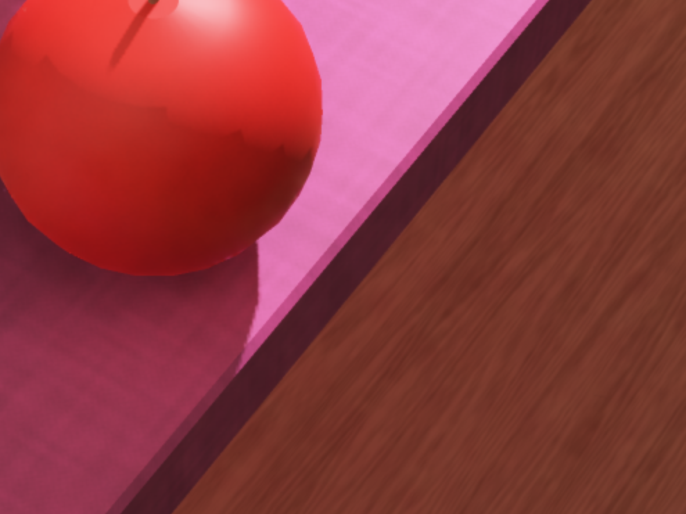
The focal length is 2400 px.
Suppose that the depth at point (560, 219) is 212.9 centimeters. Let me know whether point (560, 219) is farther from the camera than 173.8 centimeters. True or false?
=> True.
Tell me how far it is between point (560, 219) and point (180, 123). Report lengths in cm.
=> 146.9 centimeters.
